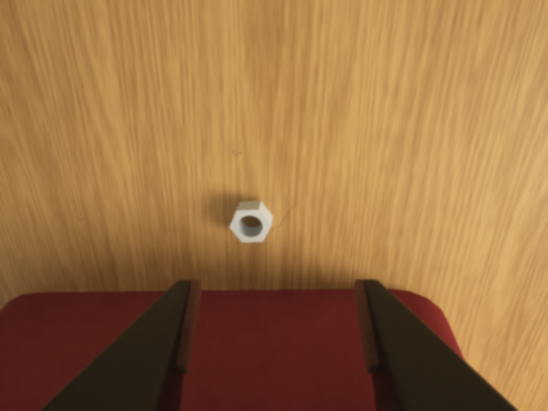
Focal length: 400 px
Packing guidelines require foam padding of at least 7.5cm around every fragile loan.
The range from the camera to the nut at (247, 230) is 17.9cm.
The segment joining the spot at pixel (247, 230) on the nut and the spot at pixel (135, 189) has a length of 5.3cm.
